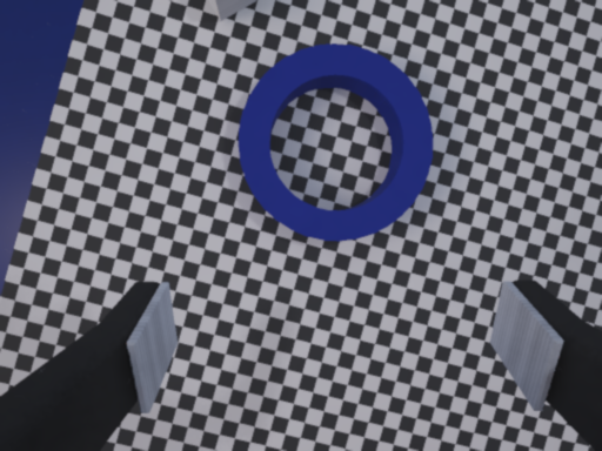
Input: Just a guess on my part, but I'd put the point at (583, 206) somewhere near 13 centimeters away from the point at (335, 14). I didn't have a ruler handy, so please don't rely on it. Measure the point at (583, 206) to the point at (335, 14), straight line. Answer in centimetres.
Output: Roughly 20 centimeters.
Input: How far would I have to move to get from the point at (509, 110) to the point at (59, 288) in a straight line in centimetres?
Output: Roughly 29.8 centimeters.
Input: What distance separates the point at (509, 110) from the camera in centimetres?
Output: Roughly 26.8 centimeters.
